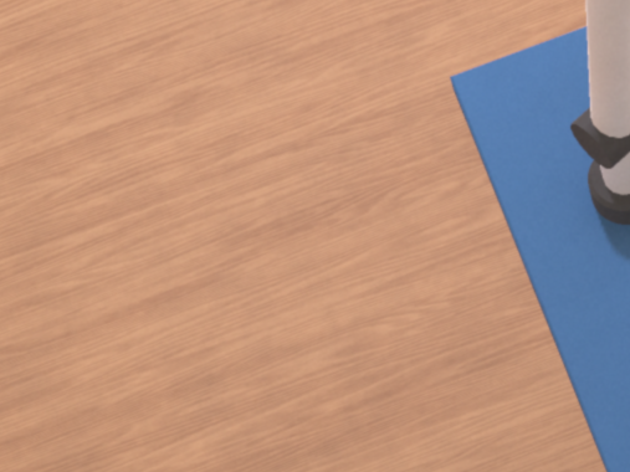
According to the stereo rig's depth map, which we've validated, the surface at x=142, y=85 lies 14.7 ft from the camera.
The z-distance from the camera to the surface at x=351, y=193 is 14.4 ft.
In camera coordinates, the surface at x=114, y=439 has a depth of 14.2 ft.
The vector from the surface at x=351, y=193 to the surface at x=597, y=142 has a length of 3.2 ft.
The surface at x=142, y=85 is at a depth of 14.7 ft.
